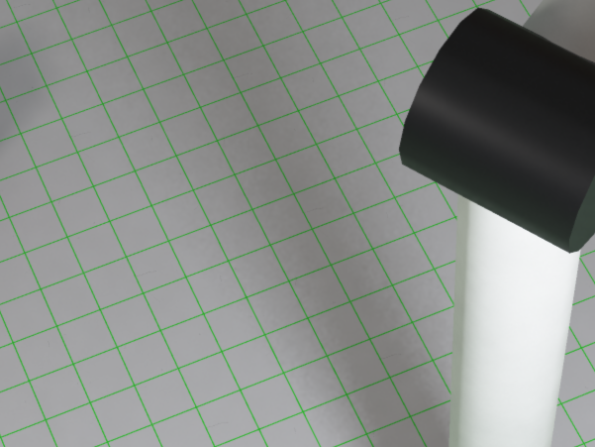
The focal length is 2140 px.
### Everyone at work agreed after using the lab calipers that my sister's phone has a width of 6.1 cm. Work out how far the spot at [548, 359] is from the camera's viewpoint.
Maybe 136.9 cm.

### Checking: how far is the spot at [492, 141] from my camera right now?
112.6 cm.

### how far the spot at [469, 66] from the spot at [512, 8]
~112.1 cm

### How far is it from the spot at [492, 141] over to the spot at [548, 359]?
Just about 28.2 cm.

